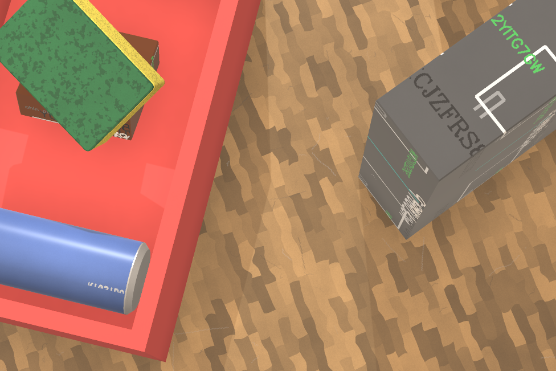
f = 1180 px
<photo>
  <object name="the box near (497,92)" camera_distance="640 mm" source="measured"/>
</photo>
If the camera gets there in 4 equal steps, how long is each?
160 mm

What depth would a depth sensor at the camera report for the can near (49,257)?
778 mm

